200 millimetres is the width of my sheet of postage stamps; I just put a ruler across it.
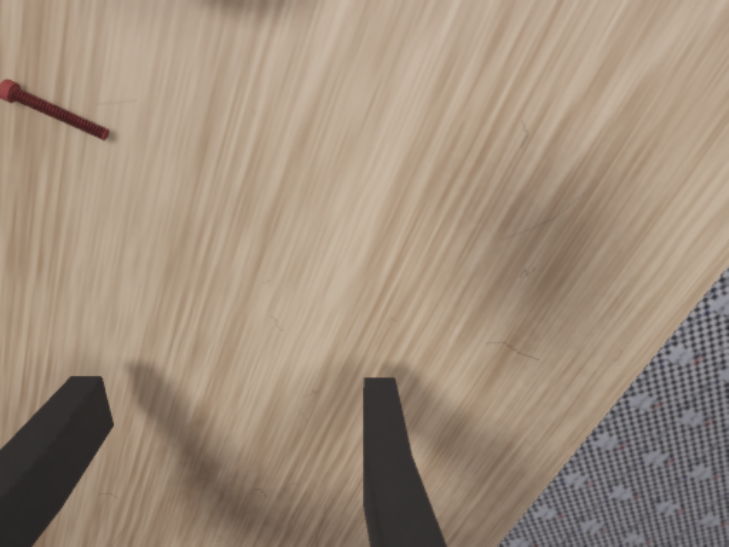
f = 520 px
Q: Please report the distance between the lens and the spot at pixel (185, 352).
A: around 150 millimetres
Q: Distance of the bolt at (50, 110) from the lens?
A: around 115 millimetres
